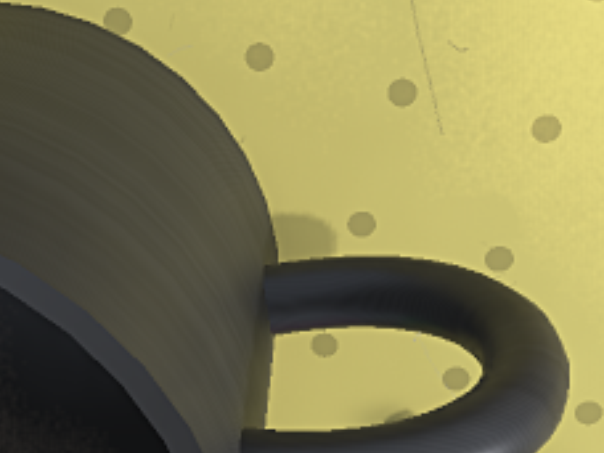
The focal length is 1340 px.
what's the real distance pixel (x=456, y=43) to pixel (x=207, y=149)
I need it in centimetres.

Roughly 4 centimetres.

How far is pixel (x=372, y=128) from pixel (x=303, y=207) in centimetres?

Roughly 1.6 centimetres.

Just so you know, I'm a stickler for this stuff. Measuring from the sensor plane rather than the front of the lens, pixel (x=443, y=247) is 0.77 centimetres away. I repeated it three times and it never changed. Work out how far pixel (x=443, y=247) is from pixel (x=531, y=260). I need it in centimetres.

Roughly 1.3 centimetres.

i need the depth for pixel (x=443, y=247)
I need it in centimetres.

That 0.77 centimetres doesn't fit this picture. I'd estimate 20.6 centimetres.

